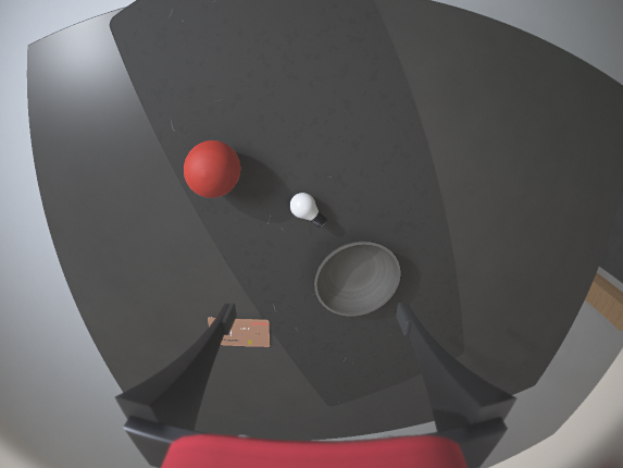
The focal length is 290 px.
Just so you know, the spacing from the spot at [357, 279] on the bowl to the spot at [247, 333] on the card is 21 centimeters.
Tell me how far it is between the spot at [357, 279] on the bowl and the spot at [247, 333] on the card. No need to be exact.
I'll go with the given 21 centimeters.
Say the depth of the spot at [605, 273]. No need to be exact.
The camera is 171 centimeters from the spot at [605, 273].
